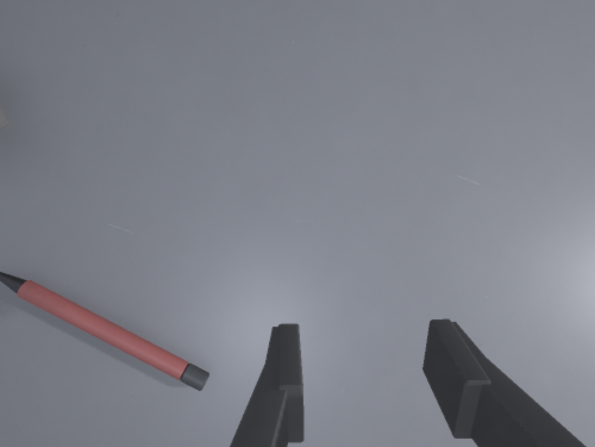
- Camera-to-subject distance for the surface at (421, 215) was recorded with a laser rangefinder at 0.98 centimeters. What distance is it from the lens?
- Roughly 23.7 centimeters. The 0.98 centimeters figure must have the wrong number or unit.
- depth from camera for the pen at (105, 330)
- I'd say 21.1 centimeters.
